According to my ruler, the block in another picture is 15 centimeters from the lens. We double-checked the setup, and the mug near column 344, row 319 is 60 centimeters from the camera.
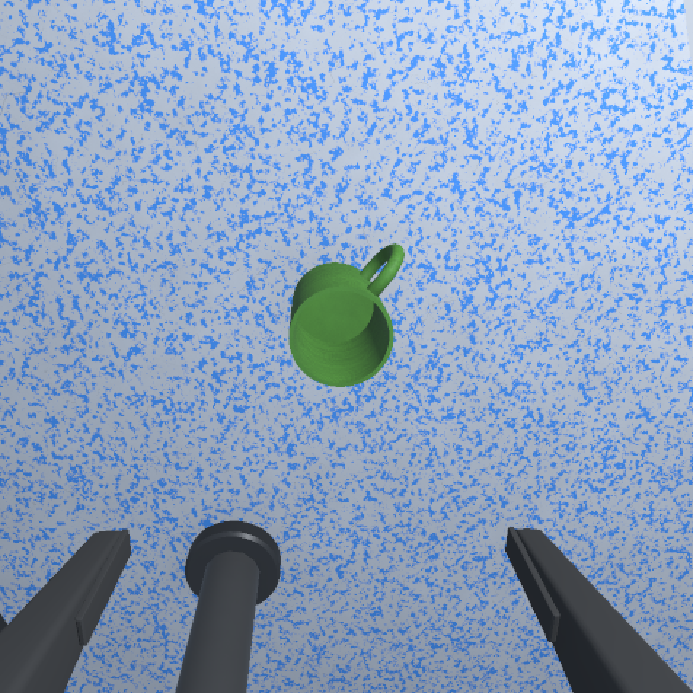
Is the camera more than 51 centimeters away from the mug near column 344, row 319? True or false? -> True.
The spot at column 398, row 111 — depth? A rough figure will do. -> 55 centimeters from the camera.
